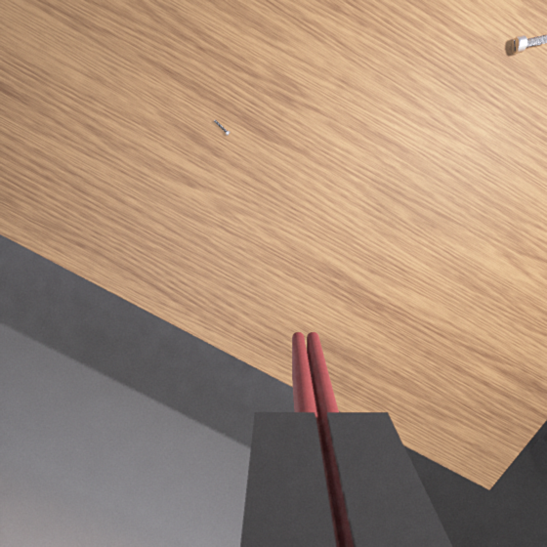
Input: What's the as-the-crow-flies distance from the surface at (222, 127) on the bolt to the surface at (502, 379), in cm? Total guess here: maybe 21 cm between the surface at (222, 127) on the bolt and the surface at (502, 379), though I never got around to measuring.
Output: 45.4
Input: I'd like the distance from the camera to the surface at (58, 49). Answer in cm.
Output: 37.1
